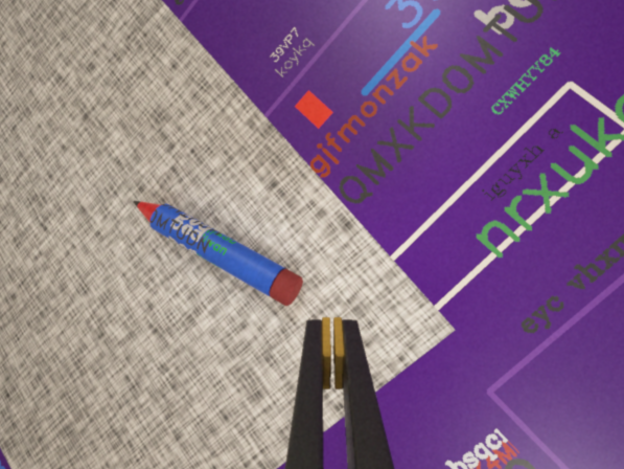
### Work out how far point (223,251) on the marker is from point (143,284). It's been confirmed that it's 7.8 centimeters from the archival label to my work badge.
Somewhere around 6.5 centimeters.

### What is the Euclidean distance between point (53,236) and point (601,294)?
~29.4 centimeters

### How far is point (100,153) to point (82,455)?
Looks like 18.2 centimeters.

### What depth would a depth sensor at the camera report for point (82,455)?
It's about 21.7 centimeters away.

